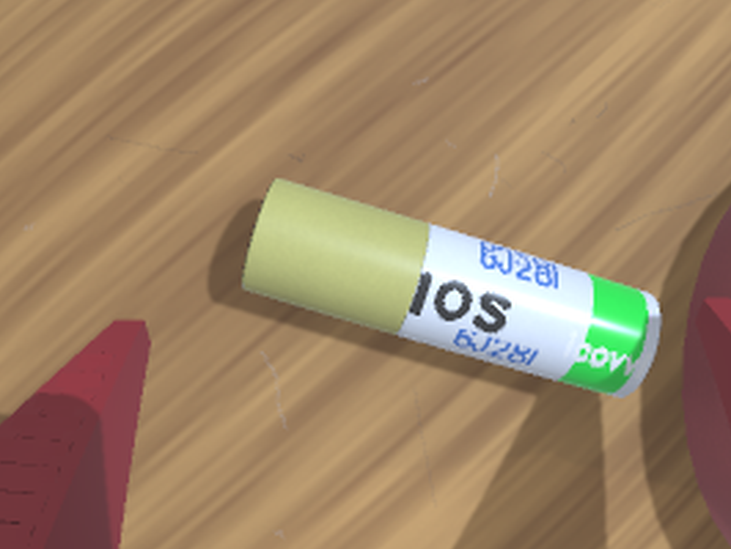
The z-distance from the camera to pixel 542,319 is 10.5 centimetres.
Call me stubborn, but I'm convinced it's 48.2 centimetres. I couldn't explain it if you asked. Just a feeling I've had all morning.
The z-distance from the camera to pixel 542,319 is 10.5 centimetres.
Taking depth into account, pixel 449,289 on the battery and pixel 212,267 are 4.1 centimetres apart.
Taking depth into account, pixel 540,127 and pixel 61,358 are 9.5 centimetres apart.
